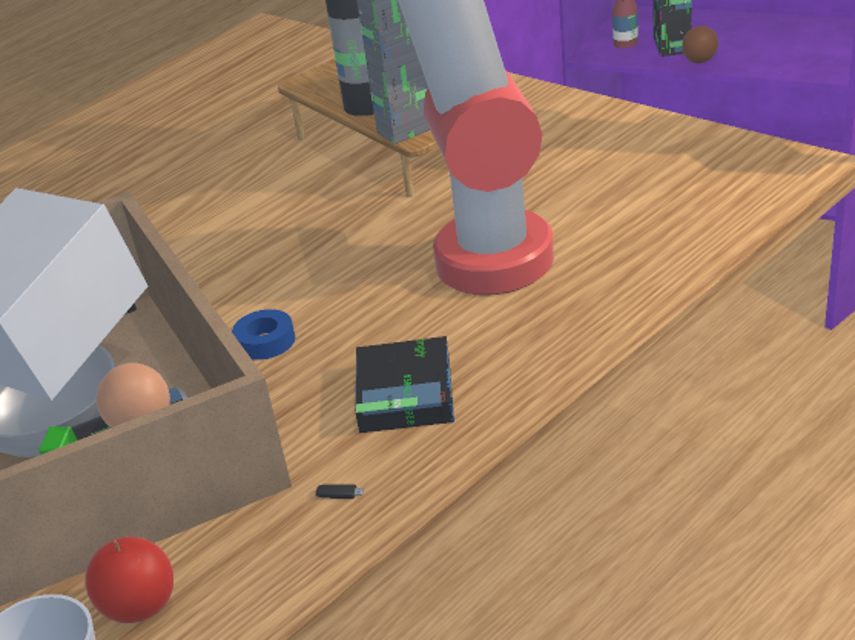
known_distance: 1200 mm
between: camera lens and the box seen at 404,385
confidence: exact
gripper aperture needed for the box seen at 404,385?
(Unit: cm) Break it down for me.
Distance ≈ 120.0 cm (as stated)
Edge pixels: (356, 390), (451, 379)
Size in pixels = sqrt((451 - 356)^2 + (390 - 379)^2) = 96 px
Focal length ≈ 1310 px
True size = distance * size in pixels / focal length = 120.0 * 96 / 1310 = 8.8 cm
